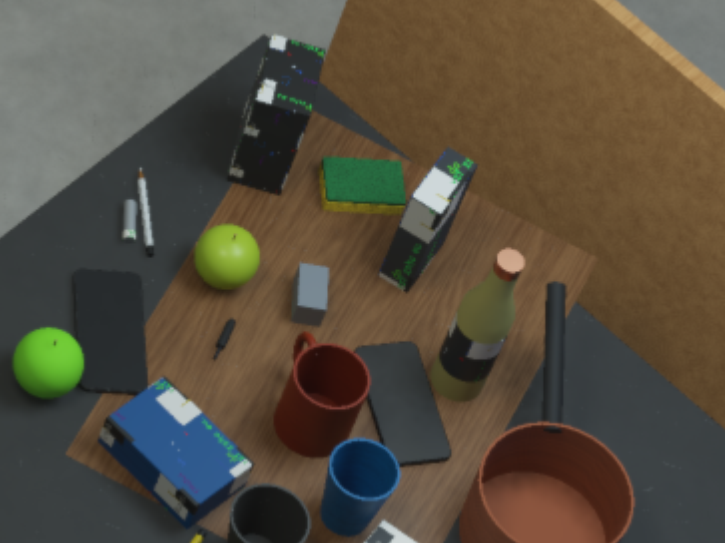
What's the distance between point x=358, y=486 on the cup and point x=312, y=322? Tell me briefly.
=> Straight-line distance, point x=358, y=486 on the cup to point x=312, y=322: 0.2 m.
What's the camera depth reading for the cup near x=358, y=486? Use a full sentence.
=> In camera coordinates, the cup near x=358, y=486 has a depth of 5.3 m.
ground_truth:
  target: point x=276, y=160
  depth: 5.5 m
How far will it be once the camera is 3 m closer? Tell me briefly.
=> That comes to 2.5 m.
